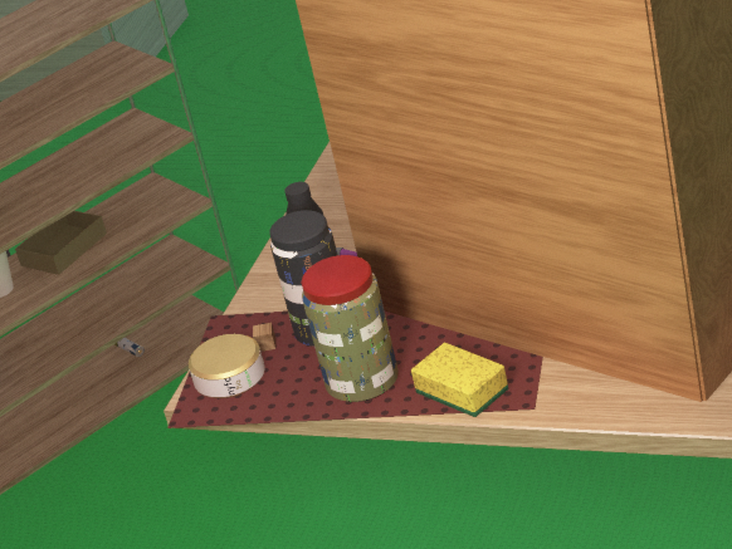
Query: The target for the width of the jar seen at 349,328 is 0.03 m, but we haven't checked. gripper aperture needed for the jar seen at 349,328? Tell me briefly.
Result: Edge to edge, the jar seen at 349,328 spans 0.08 m.
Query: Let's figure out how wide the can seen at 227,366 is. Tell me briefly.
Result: The can seen at 227,366 measures 0.08 m across.
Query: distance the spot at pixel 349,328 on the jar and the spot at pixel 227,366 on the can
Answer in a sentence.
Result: The 3D distance between the spot at pixel 349,328 on the jar and the spot at pixel 227,366 on the can comes to 0.18 m.
